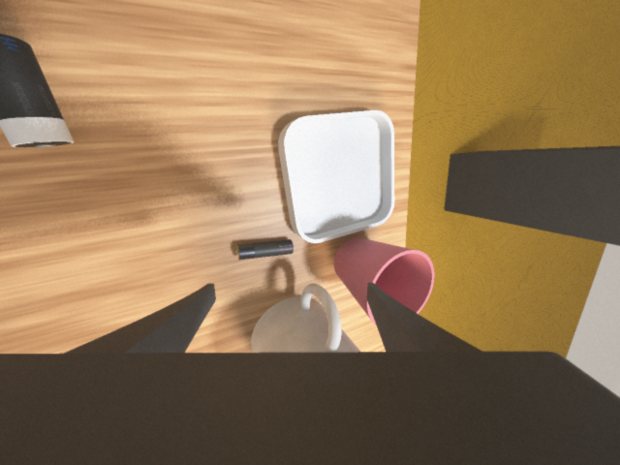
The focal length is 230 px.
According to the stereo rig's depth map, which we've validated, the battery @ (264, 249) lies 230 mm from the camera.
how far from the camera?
230 mm

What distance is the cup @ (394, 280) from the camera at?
around 277 mm

